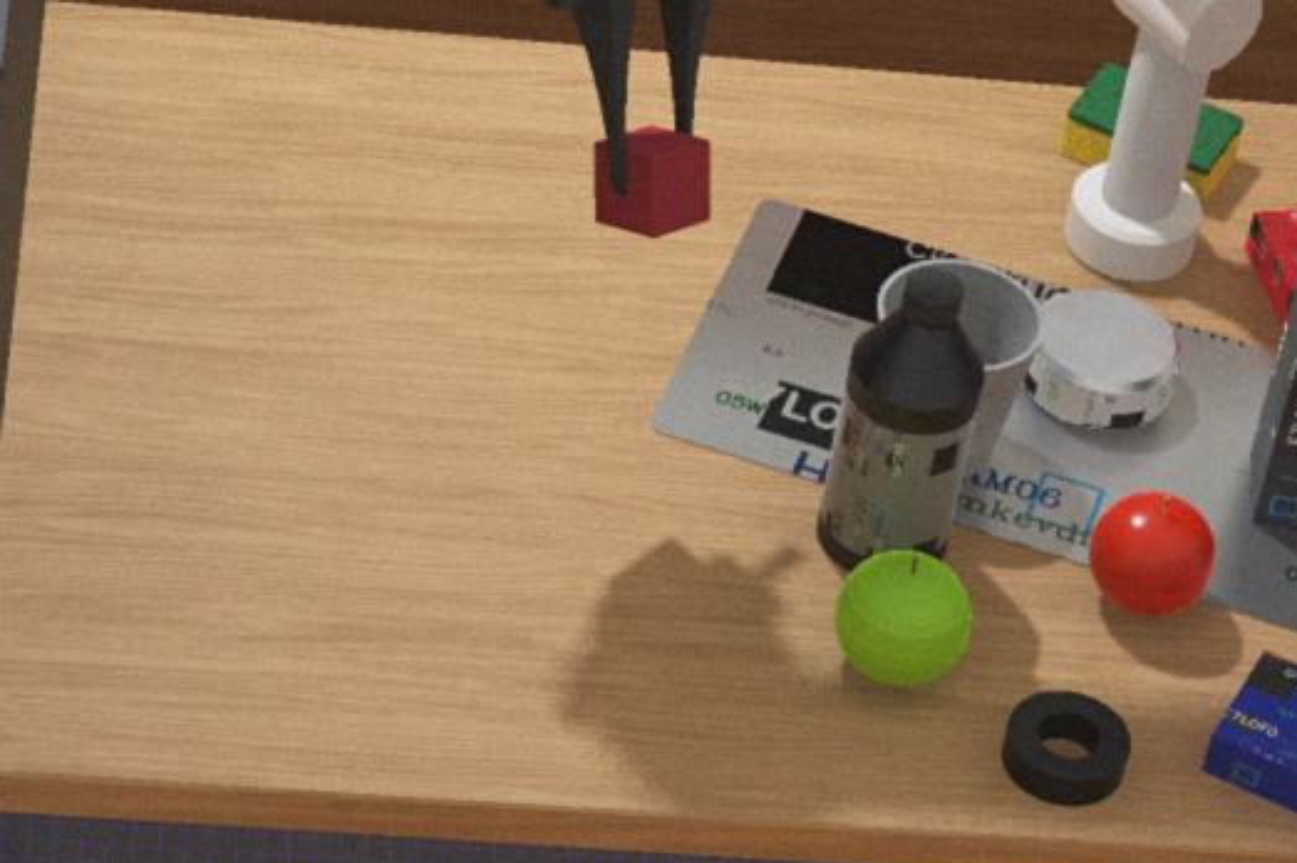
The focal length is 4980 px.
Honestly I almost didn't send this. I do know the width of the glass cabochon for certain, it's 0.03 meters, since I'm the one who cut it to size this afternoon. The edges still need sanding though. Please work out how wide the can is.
About 0.07 meters across.

